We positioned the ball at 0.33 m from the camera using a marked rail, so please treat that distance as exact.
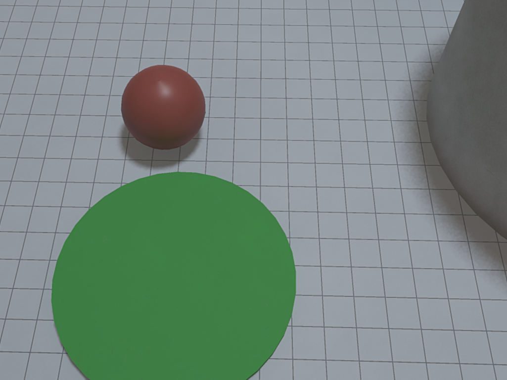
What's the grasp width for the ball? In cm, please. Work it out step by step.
Depth ≈ 33.0 cm (from the question)
Endpoints: (133, 77), (193, 137)
Size in the image = sqrt((193 - 133)^2 + (137 - 77)^2) = 85 px
Focal length ≈ 530 px
Real size = depth * size in the image / focal length = 33.0 * 85 / 530 = 5.3 cm
